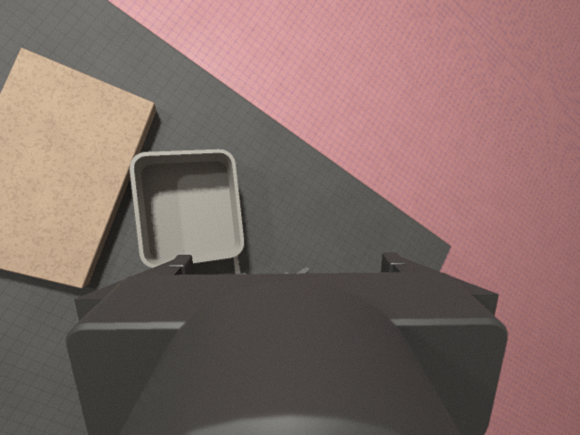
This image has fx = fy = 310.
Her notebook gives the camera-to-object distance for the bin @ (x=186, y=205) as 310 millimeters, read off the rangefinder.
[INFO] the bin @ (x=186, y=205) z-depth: 310 millimeters.
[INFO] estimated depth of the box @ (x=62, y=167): 264 millimeters.
